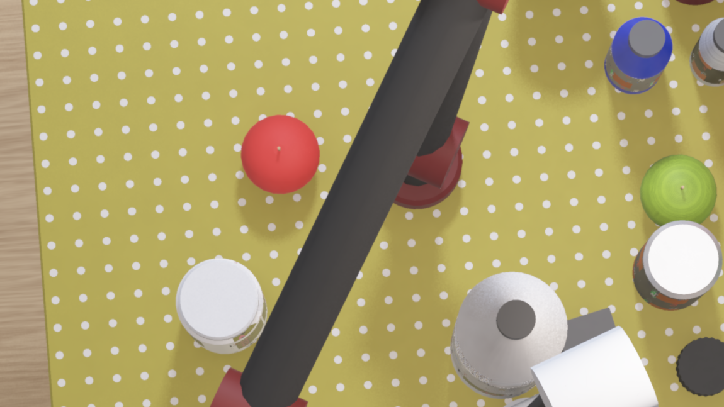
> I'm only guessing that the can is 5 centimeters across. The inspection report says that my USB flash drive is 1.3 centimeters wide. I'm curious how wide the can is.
6 centimeters
